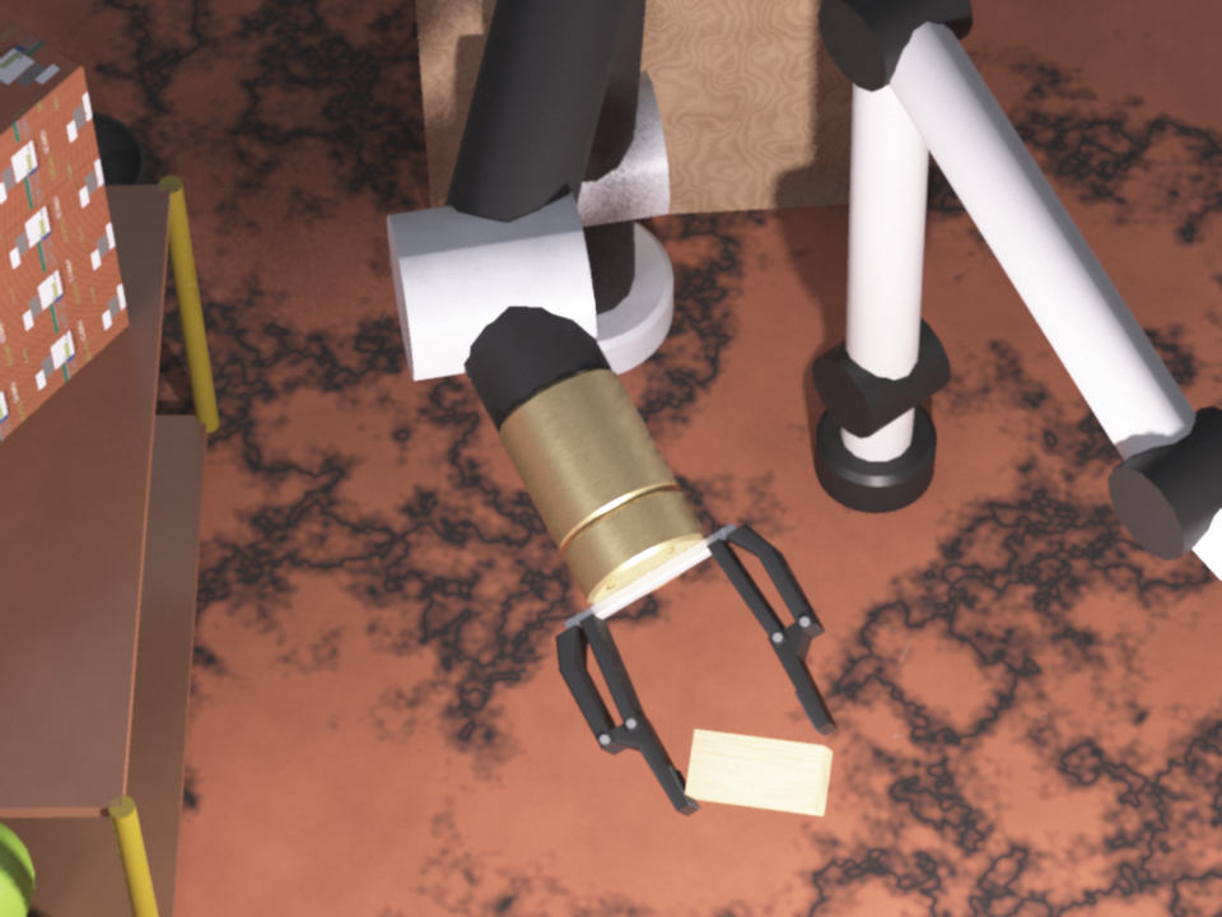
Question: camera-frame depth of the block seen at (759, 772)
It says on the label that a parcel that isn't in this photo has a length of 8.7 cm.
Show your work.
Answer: Actual span ≈ 6.6 cm
Opposite edges: (690, 763), (828, 781)
Span in the image = √((828 - 690)² + (781 - 763)²) = 139 px
Focal length ≈ 3910 px
Distance from the camera = focal length × actual span / span in the image = 3910 × 6.6 / 139 = 185.7 cm
